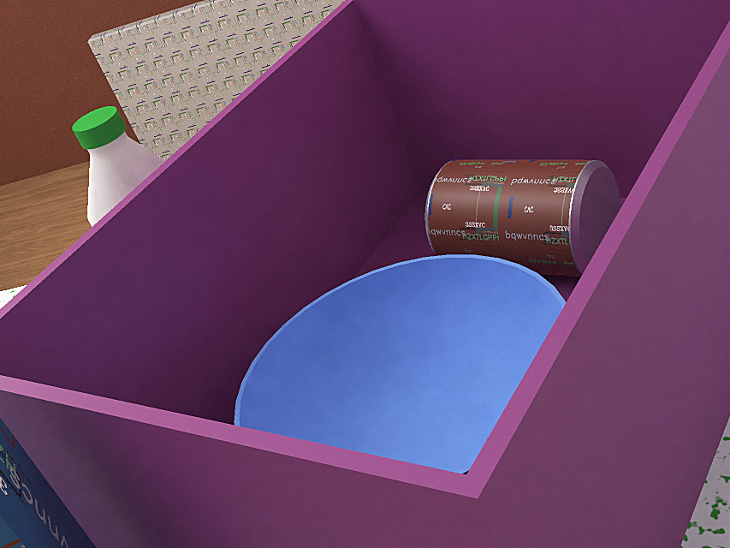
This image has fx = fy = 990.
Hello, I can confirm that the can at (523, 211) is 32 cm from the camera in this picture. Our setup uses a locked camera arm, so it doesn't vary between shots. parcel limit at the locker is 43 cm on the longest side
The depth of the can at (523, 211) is 32 cm.
